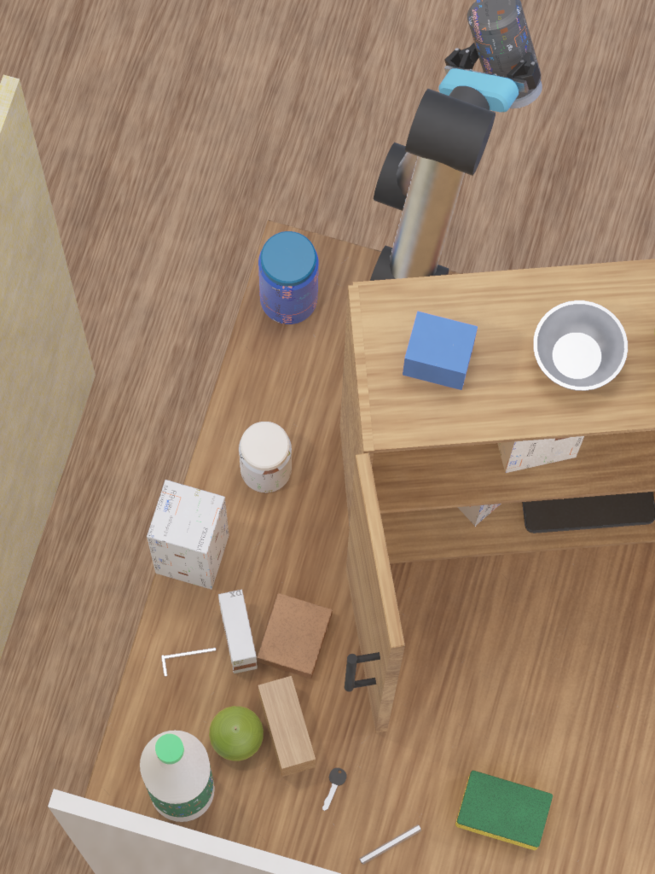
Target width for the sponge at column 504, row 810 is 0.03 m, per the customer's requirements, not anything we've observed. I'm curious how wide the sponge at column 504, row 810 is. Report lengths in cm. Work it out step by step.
Distance from the camera: about 282.3 cm
Endpoints: (495, 838), (512, 782)
Apparent size = sqrt((512 - 495)^2 + (838 - 782)^2) = 59 px
Focal length: about 2440 px
Actual size = distance from the camera * apparent size / focal length = 282.3 * 59 / 2440 = 6.8 cm
